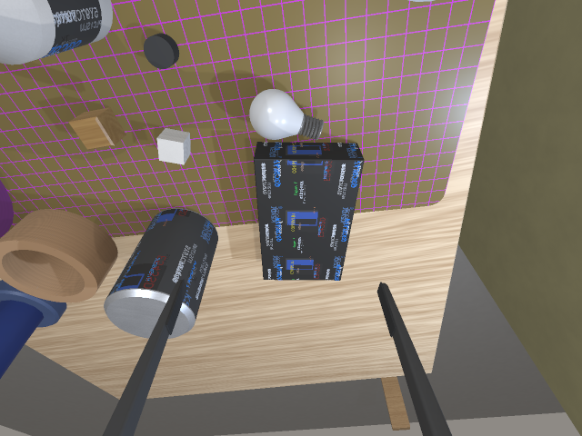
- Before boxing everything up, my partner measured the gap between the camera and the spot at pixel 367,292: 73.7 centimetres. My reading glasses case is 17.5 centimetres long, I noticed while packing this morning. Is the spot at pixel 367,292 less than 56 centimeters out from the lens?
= no
